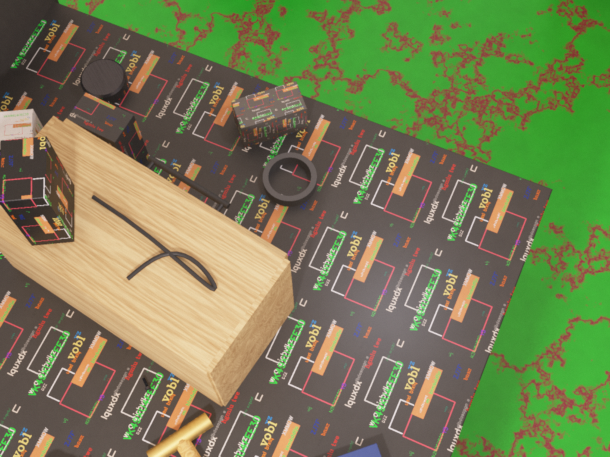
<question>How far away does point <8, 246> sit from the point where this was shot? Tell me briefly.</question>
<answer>About 4.8 feet.</answer>
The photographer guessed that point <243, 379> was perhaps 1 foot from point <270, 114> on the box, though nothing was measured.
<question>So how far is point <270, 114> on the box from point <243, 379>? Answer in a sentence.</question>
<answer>They're about 1.5 feet apart.</answer>
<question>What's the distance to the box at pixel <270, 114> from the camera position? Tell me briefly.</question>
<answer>Depth: 5.4 feet.</answer>
